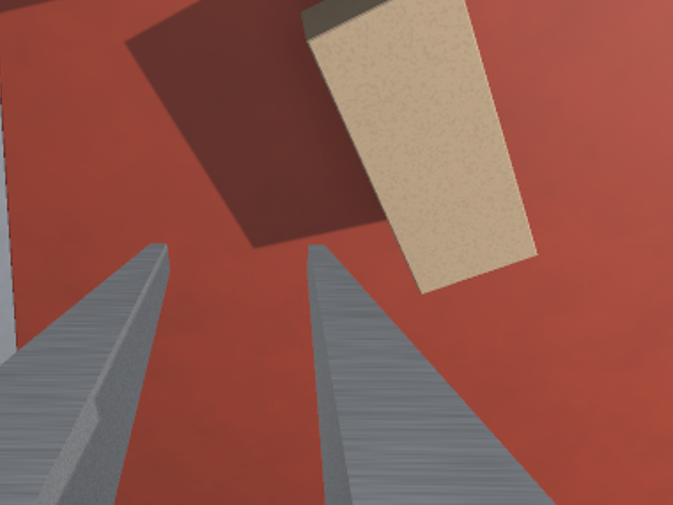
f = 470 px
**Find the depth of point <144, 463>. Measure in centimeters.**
The camera is separated from point <144, 463> by 52.8 cm.

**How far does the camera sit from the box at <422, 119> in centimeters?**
Along the camera's viewing axis, the box at <422, 119> is 23.2 cm out.

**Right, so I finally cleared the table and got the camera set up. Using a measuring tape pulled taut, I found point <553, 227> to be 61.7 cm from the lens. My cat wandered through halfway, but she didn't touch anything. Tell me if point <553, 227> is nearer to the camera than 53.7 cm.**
nope

